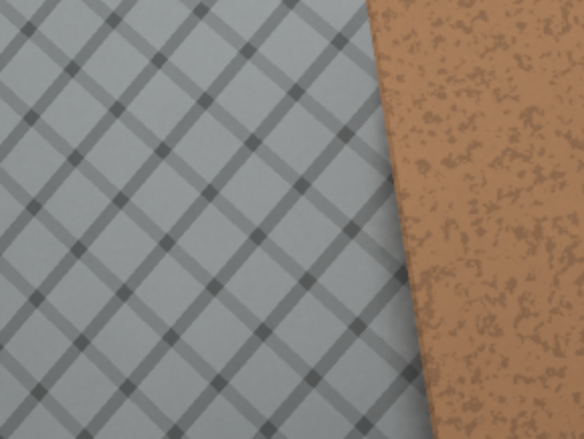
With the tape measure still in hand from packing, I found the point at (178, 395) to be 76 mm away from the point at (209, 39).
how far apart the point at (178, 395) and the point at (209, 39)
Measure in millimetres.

76

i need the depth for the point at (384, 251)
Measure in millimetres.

150

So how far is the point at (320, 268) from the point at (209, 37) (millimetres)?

55

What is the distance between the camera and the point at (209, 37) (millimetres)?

161

